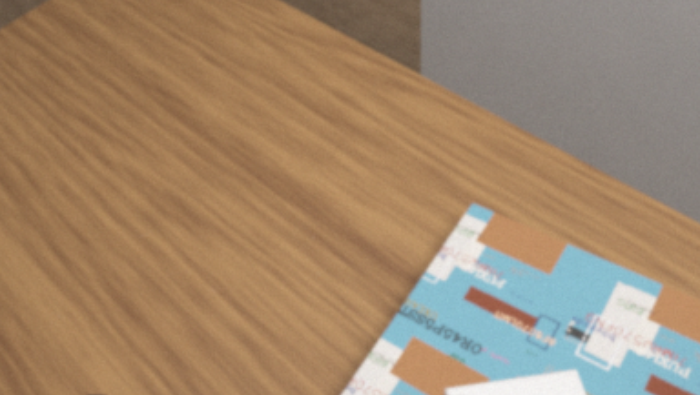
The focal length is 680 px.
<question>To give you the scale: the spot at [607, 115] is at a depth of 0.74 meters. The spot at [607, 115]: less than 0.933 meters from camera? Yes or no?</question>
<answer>Yes.</answer>
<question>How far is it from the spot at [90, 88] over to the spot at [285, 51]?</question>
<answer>Roughly 0.12 meters.</answer>
